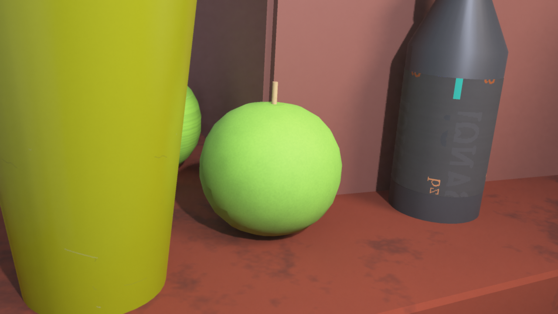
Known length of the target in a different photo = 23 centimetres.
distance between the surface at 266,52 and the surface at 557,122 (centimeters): 21.5
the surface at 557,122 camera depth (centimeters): 35.6
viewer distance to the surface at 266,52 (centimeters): 27.4
